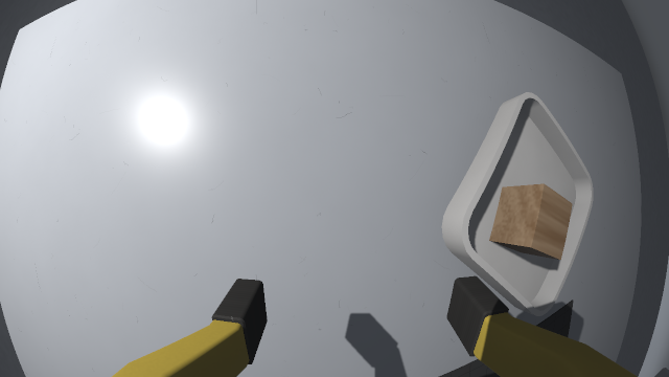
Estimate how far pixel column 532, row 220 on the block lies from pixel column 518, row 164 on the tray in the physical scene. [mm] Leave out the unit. 63
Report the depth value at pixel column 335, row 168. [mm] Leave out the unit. 160
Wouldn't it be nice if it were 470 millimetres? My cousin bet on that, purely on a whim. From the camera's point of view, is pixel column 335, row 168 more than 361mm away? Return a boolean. False
